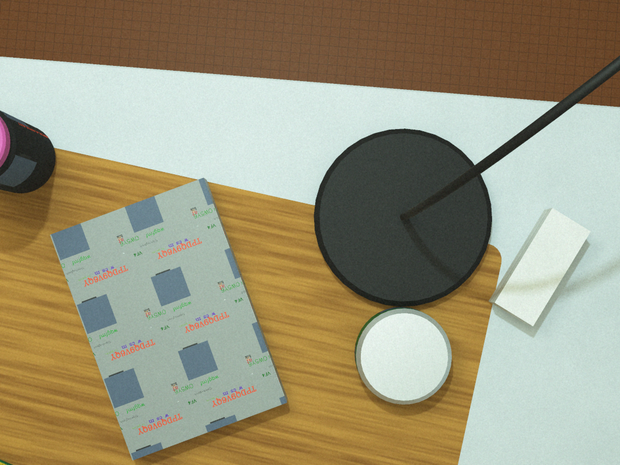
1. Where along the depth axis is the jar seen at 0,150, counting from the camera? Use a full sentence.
Along the camera's viewing axis, the jar seen at 0,150 is 74.3 centimetres out.
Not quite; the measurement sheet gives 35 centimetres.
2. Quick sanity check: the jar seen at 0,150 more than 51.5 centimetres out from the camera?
nope
